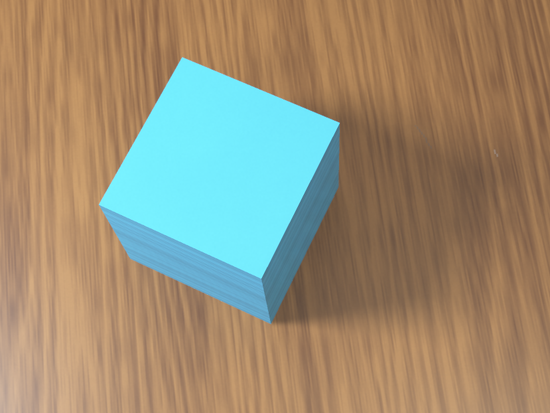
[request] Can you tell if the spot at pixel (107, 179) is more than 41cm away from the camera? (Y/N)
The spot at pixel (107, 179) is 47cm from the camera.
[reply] Y.
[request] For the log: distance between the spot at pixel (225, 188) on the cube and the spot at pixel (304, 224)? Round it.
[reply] 4cm.
